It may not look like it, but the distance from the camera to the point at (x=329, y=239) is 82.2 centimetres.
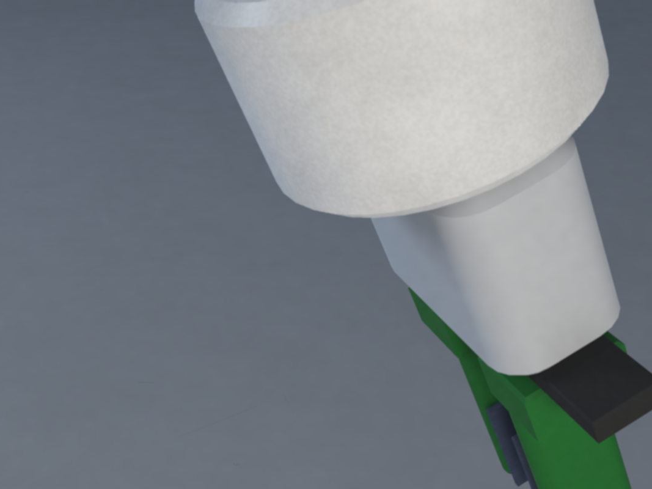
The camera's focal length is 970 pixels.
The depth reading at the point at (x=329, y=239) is 82.2 centimetres.
